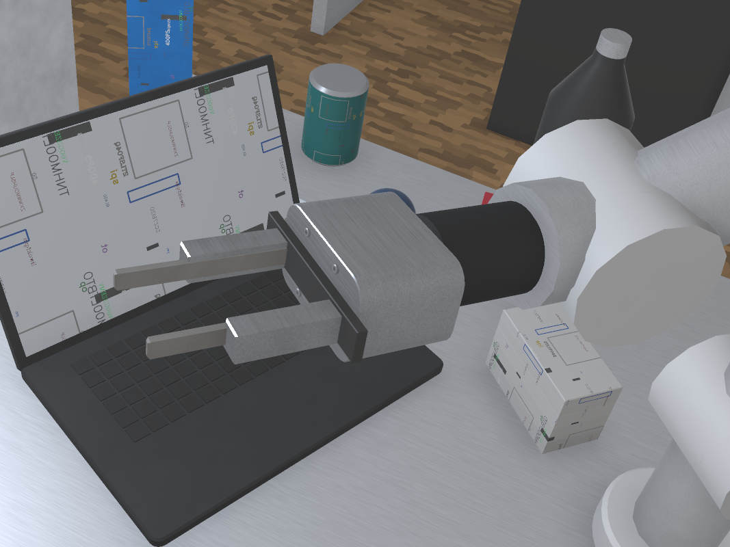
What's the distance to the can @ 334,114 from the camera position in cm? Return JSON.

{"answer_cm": 113.8}

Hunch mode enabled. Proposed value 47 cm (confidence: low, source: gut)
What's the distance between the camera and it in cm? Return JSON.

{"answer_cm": 113.8}

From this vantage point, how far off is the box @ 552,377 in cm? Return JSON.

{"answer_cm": 86.8}

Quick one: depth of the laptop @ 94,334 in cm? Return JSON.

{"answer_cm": 91.4}

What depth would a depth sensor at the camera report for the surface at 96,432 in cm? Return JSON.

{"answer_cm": 83.2}

